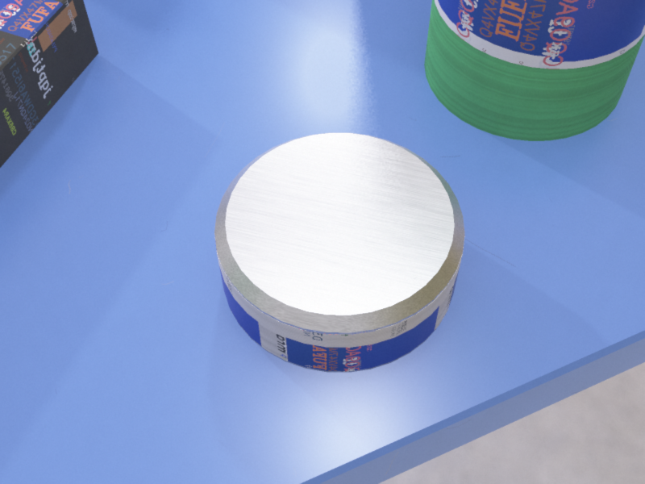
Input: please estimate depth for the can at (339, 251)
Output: Approx. 27.1 cm
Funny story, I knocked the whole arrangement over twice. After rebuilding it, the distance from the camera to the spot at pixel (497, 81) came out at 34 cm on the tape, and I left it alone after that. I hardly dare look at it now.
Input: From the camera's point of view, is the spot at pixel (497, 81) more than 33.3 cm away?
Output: Yes
